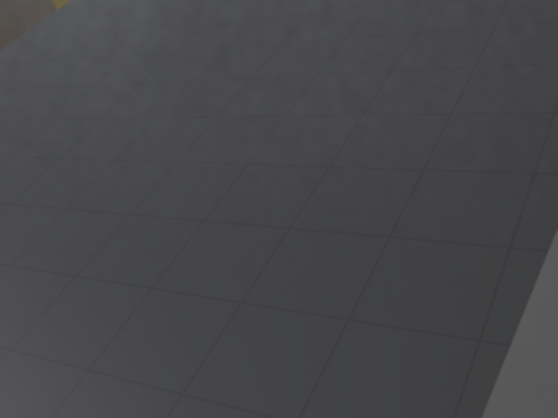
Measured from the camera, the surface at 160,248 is 312 millimetres away.
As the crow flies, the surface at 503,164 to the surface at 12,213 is 259 millimetres.
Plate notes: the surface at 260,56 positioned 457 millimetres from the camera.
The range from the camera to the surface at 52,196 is 381 millimetres.
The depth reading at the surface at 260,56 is 457 millimetres.
